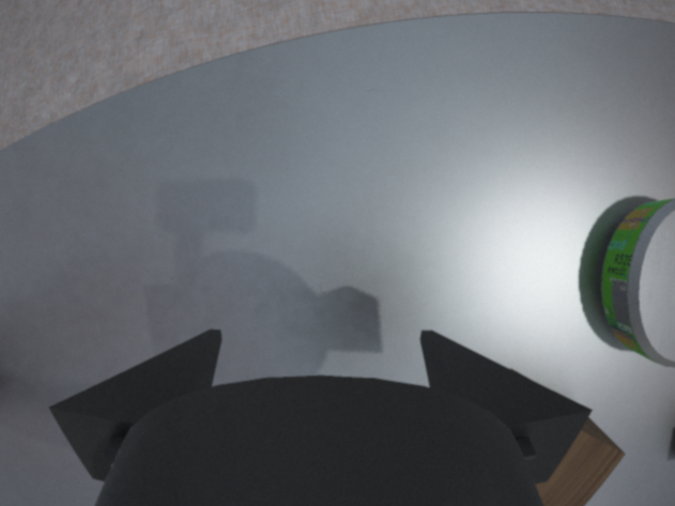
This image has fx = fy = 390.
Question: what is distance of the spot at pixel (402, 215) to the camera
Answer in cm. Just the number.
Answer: 18.9

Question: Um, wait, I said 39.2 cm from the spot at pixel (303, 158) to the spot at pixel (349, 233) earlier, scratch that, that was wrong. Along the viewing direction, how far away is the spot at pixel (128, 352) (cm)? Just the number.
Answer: 21.5

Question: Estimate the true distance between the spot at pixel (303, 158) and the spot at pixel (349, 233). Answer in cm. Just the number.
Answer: 4.5

